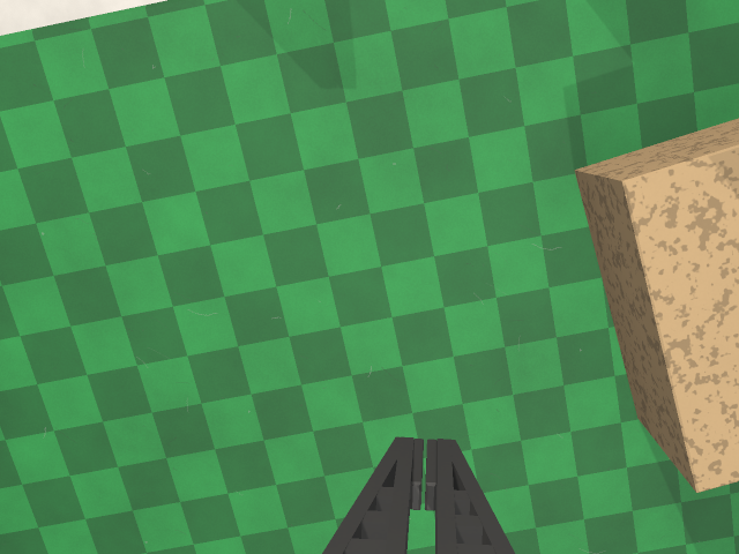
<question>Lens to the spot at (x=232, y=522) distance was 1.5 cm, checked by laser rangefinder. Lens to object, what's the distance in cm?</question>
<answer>About 35.2 cm, going by the photo. Is 1.5 cm a typo?</answer>
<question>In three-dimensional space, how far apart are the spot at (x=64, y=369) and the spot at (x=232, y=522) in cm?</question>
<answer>roughly 12.1 cm</answer>
